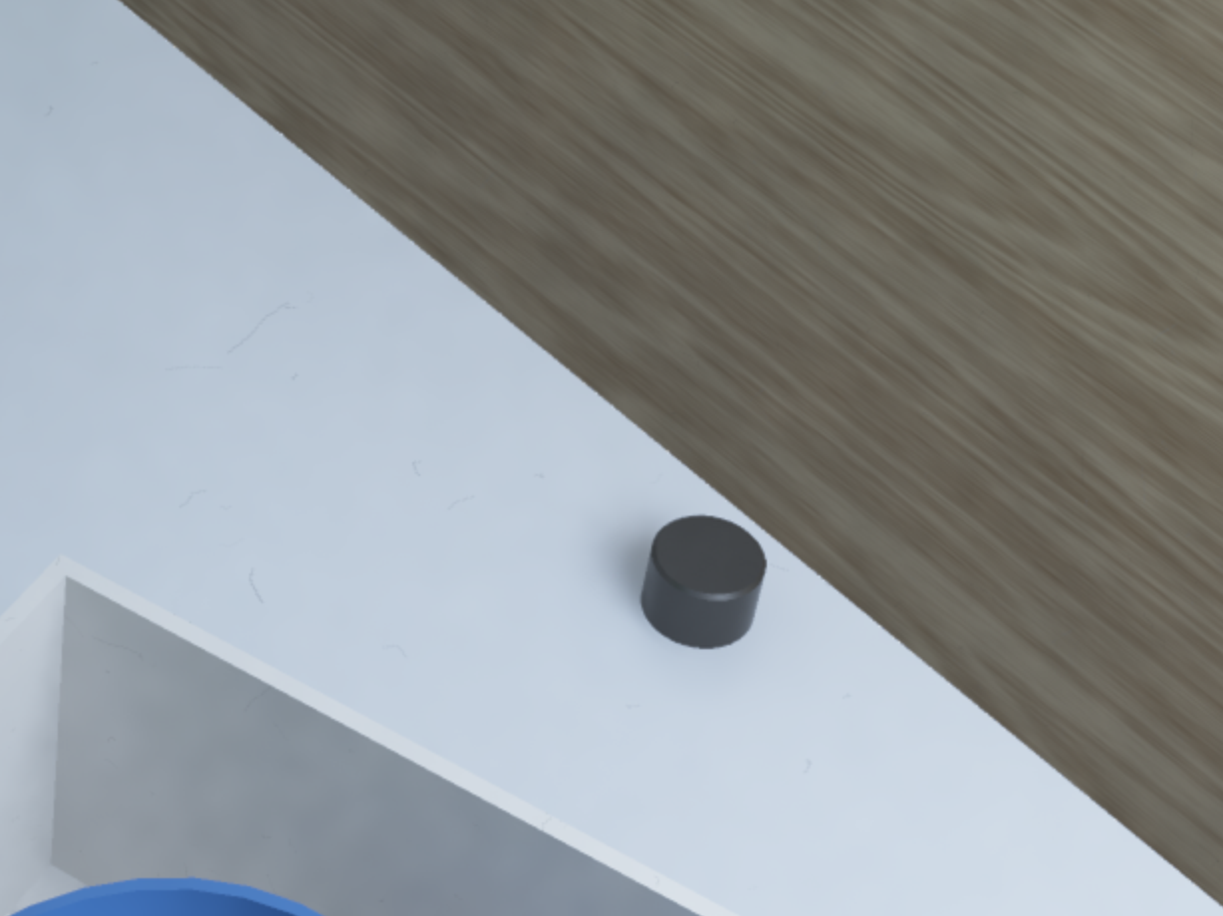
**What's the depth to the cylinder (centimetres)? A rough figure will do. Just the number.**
103

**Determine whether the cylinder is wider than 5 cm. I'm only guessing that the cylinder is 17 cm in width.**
no

